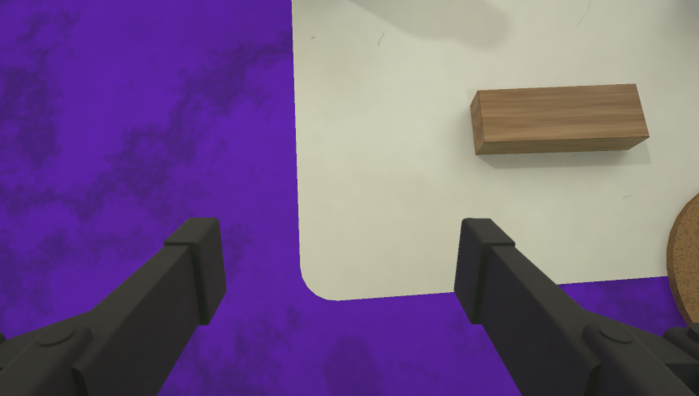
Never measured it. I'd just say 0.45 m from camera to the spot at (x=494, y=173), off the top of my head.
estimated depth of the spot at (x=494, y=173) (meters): 0.18
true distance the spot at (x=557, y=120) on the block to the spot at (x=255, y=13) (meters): 0.17
